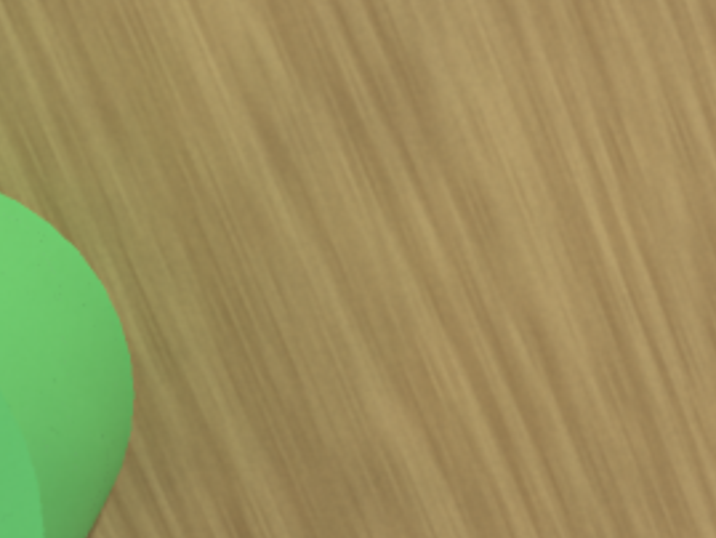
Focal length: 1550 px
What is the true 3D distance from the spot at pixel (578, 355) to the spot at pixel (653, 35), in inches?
1.6 inches

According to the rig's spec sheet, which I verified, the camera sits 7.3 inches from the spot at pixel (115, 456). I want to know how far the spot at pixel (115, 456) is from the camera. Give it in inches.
7.3 inches

